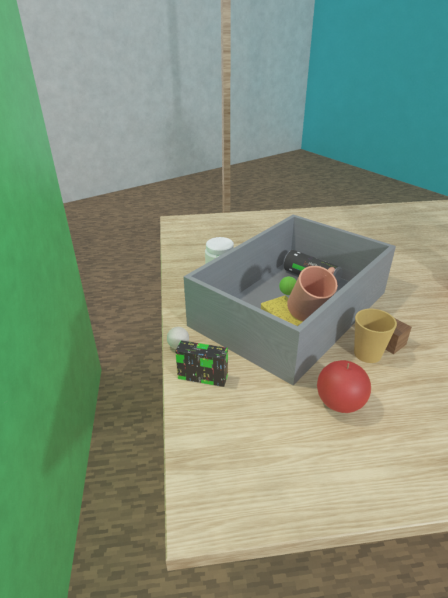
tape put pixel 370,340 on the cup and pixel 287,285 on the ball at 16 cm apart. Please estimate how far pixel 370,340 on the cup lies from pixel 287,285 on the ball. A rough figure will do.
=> 16 cm
